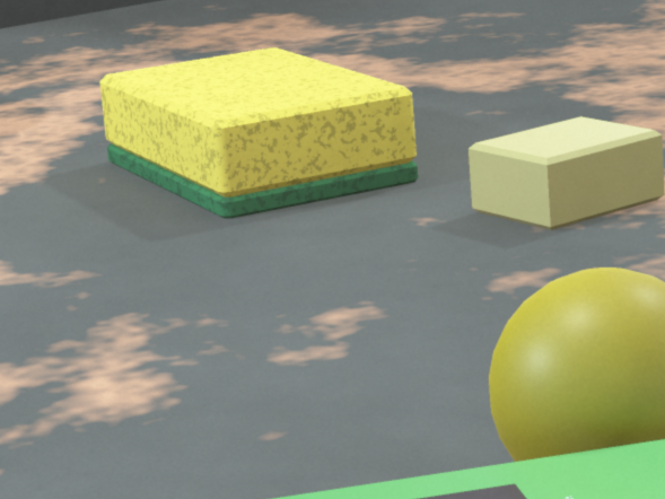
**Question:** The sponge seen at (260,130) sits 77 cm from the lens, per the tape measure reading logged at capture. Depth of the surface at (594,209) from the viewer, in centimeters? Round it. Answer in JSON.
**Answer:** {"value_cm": 73}

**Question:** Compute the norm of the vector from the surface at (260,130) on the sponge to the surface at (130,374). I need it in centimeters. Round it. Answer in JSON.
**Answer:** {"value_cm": 18}

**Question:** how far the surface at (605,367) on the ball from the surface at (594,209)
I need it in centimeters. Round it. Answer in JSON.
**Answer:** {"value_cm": 27}

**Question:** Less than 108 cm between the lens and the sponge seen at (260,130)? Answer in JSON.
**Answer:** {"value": true}

